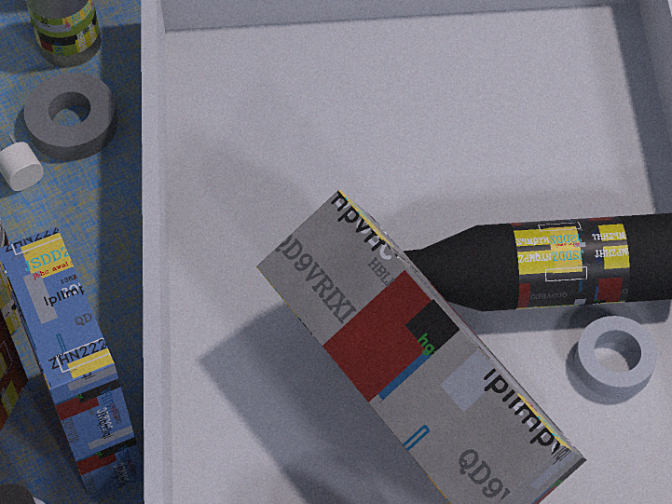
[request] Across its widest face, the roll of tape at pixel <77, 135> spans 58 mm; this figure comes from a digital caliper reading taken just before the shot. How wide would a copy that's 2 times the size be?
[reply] 116 mm
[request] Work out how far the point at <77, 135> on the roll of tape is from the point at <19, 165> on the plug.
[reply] Approx. 44 mm
